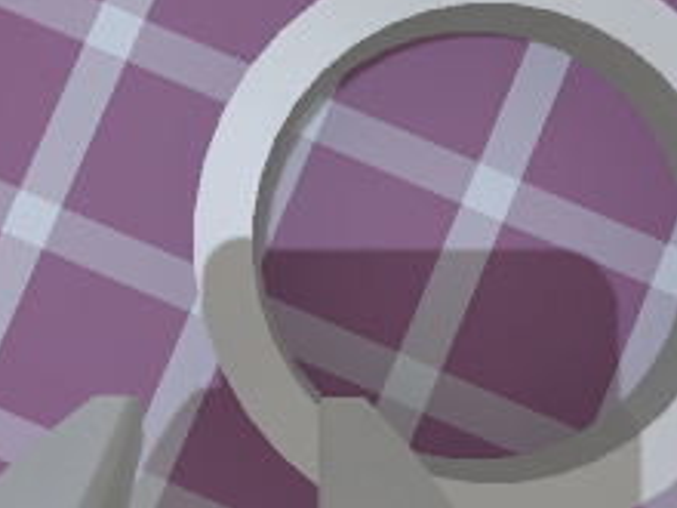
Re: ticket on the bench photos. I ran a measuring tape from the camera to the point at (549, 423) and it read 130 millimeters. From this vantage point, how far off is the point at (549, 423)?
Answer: 130 millimeters
